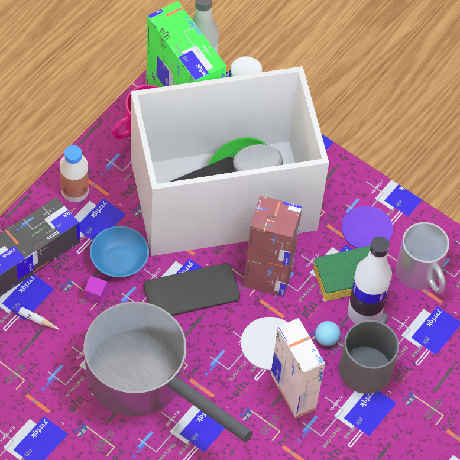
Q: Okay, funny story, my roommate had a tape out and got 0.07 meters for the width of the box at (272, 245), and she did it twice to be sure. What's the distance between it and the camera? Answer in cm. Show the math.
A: True size = 7.0 cm, as given
Edges: (248, 242), (295, 249)
Apparent size = √((295 − 248)² + (249 − 242)²) = 48 px
Focal length ≈ 1860 px
Distance = focal length × true size / apparent size = 1860 × 7.0 / 48 = 271.2 cm
